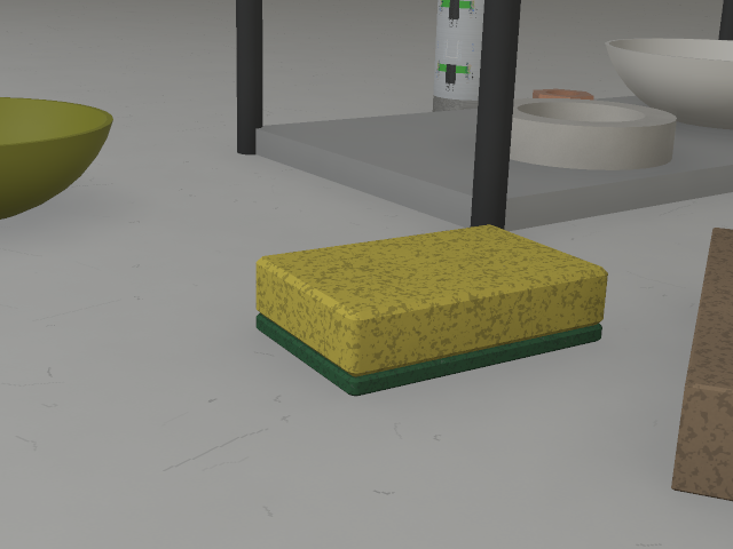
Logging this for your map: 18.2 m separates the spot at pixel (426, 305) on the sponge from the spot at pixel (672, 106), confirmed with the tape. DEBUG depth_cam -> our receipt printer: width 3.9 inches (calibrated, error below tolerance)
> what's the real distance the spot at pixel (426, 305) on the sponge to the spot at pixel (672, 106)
That 18.2 m doesn't fit this picture. I'd estimate 18.2 inches.
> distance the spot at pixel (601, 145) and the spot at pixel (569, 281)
About 9.4 inches
